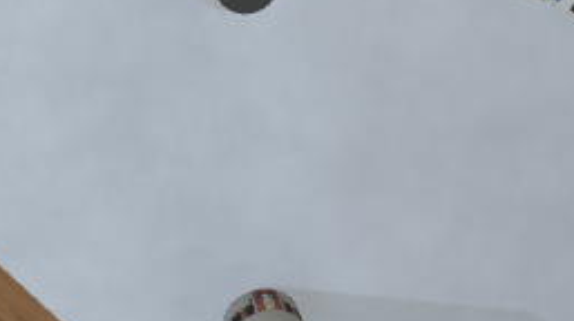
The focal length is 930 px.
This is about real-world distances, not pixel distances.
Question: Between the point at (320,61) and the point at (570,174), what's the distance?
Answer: roughly 8.1 in

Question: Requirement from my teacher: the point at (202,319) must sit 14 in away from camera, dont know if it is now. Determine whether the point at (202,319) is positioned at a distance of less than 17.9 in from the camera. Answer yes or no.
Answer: no

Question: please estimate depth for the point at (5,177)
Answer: roughly 21.6 in

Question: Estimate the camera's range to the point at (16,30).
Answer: roughly 20.3 in

